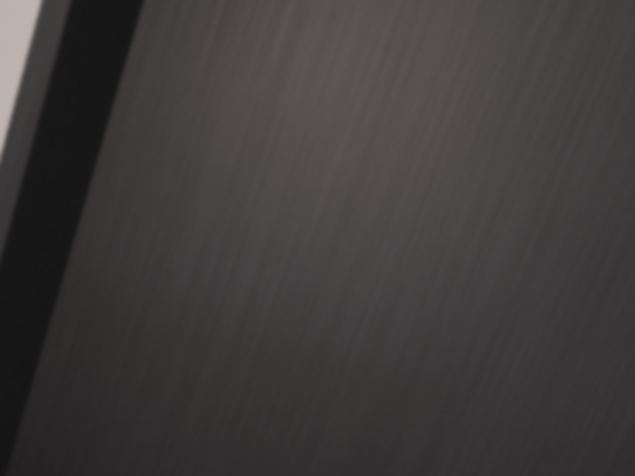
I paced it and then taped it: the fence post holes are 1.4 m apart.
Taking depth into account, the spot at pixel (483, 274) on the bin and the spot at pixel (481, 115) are 0.03 m apart.
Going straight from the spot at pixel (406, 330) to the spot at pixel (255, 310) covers 0.03 m.
